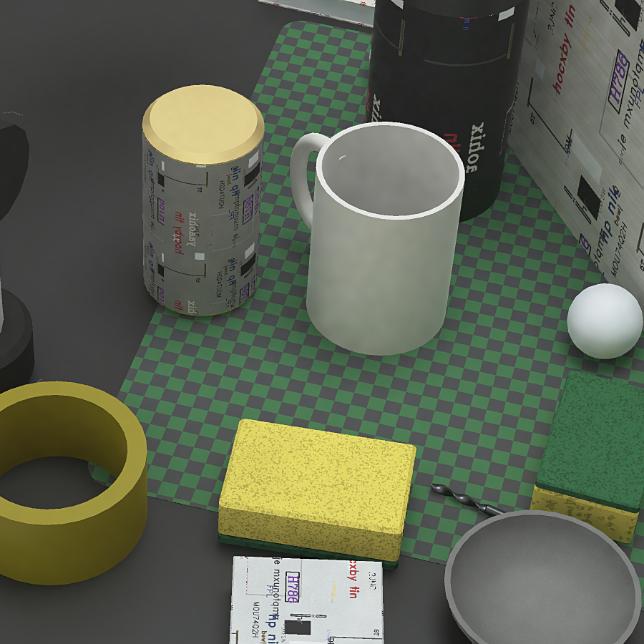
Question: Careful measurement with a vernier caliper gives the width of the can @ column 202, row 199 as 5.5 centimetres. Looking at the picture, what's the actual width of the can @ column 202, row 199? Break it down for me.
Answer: True size ≈ 5.5 cm (as stated)
Answer: 5.5 cm
